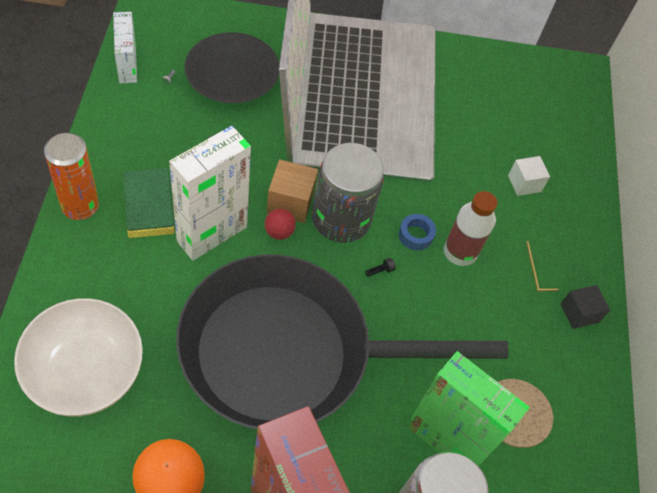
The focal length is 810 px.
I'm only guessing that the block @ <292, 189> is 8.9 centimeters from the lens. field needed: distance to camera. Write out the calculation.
Physical size ≈ 6.0 cm
Endpoints: (270, 186), (312, 196)
Apparent size = sqrt((312 - 270)^2 + (196 - 186)^2) = 43 px
Depth = focal length * physical size / apparent size = 810 * 6.0 / 43 = 113.0 cm
